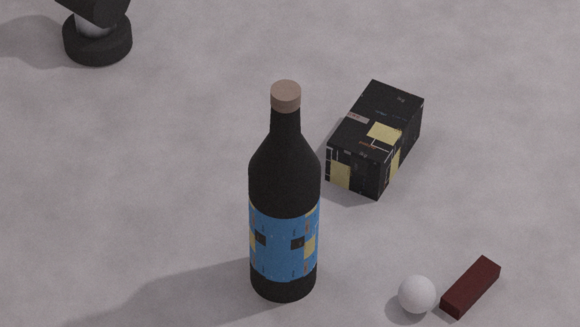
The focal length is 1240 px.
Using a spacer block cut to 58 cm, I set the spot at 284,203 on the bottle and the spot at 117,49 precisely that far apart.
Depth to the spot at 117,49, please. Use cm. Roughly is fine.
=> 202 cm.
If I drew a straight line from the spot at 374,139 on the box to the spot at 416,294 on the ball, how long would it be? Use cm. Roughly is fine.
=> 26 cm.
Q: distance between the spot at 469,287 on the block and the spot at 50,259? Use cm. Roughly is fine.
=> 59 cm.
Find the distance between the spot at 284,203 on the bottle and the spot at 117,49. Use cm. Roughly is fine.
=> 58 cm.
